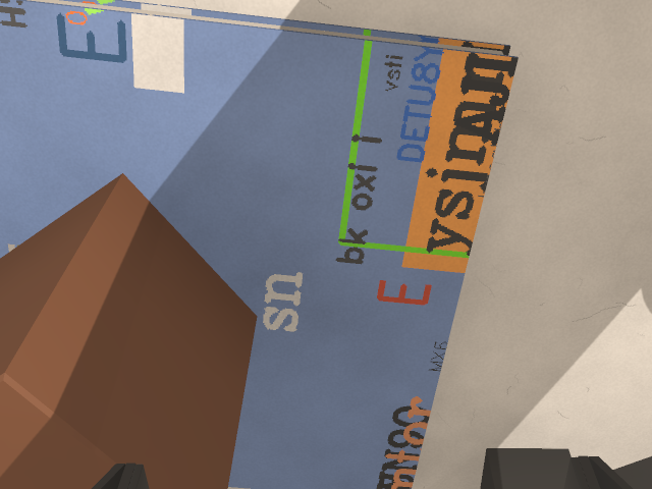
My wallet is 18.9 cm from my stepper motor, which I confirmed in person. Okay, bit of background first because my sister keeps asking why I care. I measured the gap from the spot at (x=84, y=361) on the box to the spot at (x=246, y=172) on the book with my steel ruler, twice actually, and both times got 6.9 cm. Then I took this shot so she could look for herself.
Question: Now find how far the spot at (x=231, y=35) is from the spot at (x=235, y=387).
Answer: The segment joining the spot at (x=235, y=387) and the spot at (x=231, y=35) has a length of 8.8 cm.

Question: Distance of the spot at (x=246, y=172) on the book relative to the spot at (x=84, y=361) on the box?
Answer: Taking depth into account, the spot at (x=84, y=361) on the box and the spot at (x=246, y=172) on the book are 6.9 cm apart.

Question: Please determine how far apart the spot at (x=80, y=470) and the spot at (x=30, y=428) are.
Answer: A straight line from the spot at (x=80, y=470) to the spot at (x=30, y=428) would be 1.3 cm long.

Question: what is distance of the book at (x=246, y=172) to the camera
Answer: Seen from the camera, the book at (x=246, y=172) lies at a depth of 19.1 cm.

